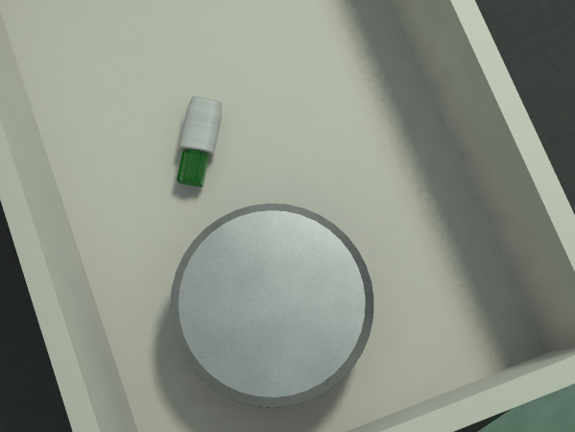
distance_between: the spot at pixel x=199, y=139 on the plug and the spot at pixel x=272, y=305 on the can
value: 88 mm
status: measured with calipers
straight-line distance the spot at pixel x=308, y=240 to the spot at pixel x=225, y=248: 35 mm.
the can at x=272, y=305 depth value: 344 mm.
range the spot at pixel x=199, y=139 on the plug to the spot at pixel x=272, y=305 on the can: 88 mm.
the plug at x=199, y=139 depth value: 381 mm.
